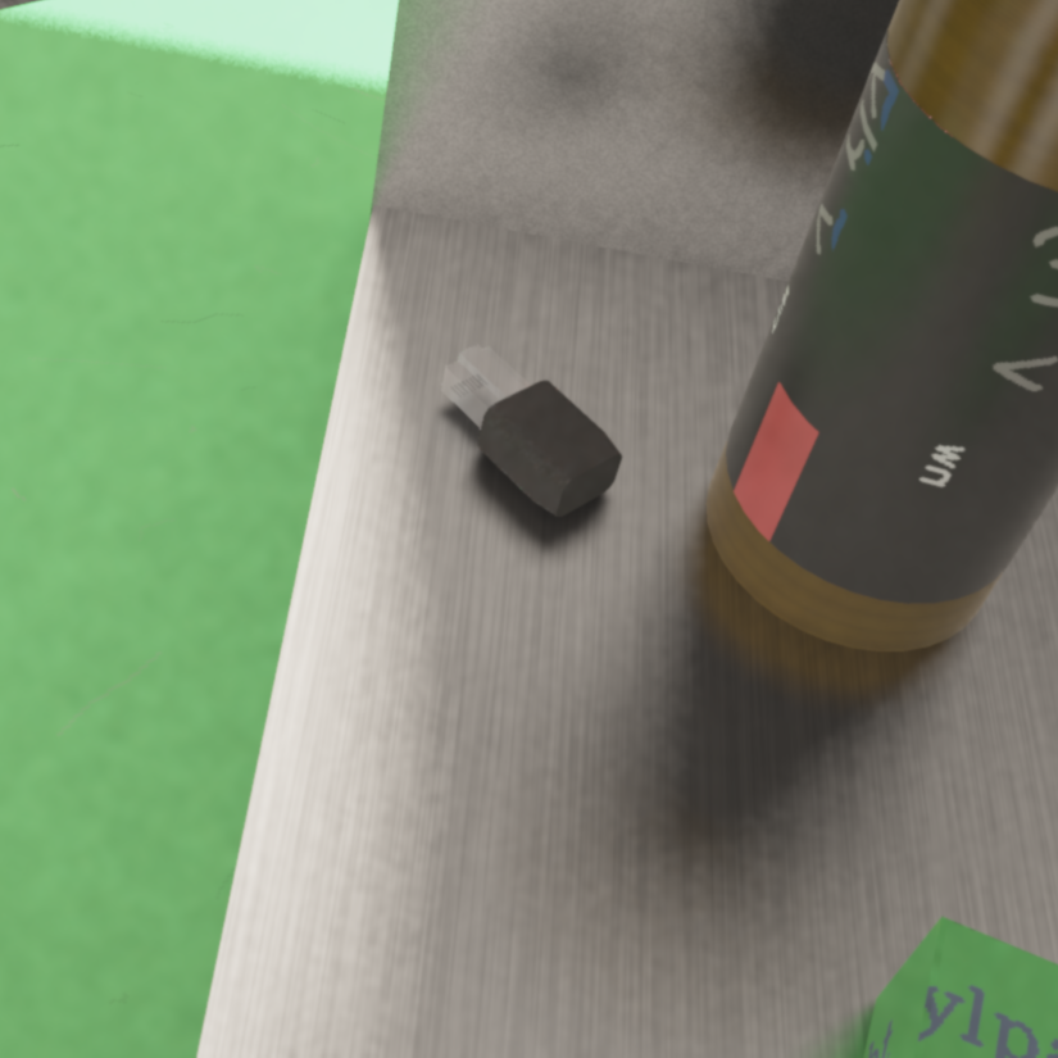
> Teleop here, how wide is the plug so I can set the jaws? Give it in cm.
2 centimeters
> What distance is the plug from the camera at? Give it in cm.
30 centimeters
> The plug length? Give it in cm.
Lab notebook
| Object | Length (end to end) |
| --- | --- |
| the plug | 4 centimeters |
4 centimeters
